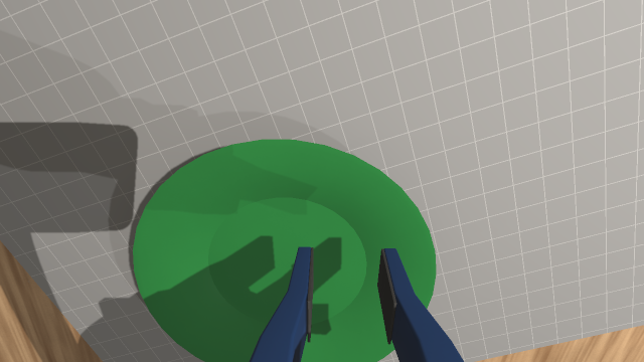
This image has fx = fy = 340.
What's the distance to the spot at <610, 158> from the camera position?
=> 16.5 centimetres
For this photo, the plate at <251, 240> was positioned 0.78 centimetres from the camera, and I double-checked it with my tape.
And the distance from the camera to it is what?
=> About 18.1 centimetres, going by the photo. Is 0.78 centimetres a typo?
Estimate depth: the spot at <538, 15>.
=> 14.1 centimetres
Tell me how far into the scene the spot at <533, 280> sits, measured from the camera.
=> 19.5 centimetres
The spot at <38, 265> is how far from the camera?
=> 19.4 centimetres
